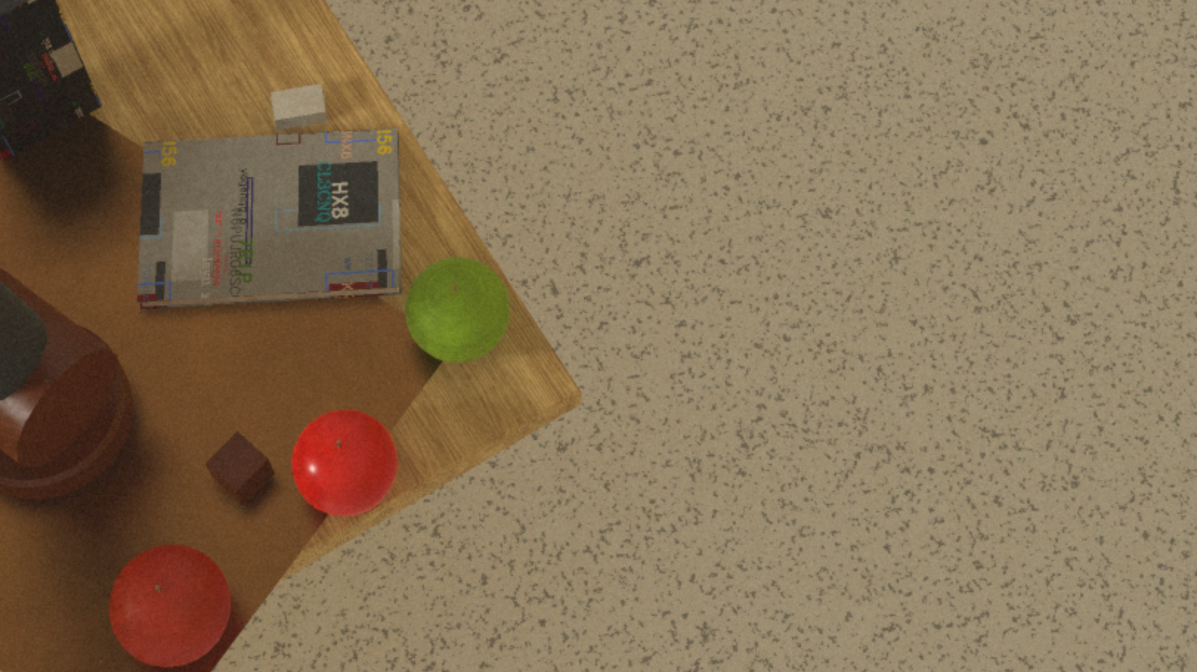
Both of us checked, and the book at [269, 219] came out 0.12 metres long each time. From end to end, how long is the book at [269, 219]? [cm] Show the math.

Real size: about 12.0 cm, as given
Answer: 12.0 cm
